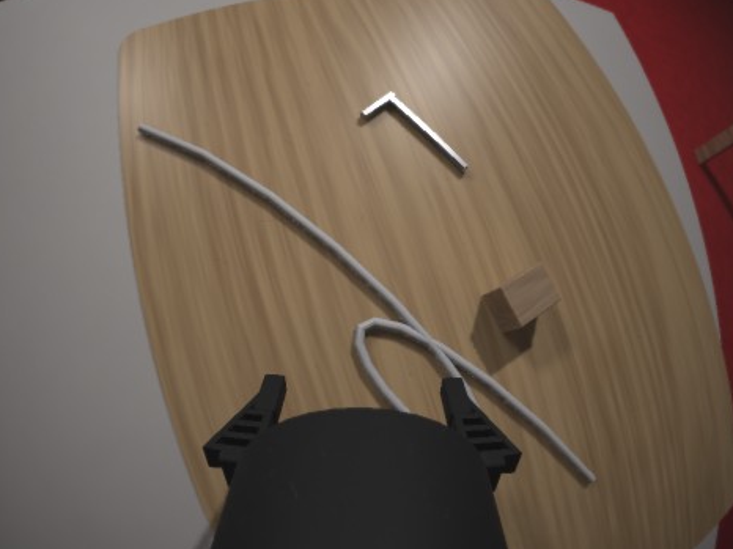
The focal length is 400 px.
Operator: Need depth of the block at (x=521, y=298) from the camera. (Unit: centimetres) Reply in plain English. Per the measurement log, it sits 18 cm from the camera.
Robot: 18 cm, as you mentioned.
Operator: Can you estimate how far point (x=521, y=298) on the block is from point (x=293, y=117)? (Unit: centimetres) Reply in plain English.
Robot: I get 15.2 cm.
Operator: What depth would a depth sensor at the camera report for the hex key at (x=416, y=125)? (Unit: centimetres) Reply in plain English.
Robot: The camera is 21.3 cm from the hex key at (x=416, y=125).
